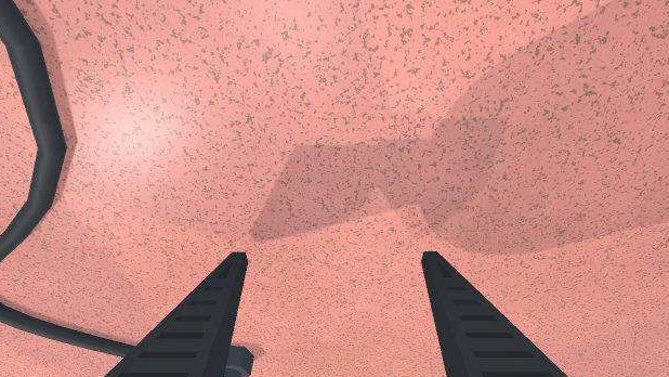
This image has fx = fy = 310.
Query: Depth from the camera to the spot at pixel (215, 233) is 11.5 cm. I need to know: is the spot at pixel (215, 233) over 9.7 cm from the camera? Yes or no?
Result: Yes.
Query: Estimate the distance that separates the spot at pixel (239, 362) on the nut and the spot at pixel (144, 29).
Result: 15.5 cm.
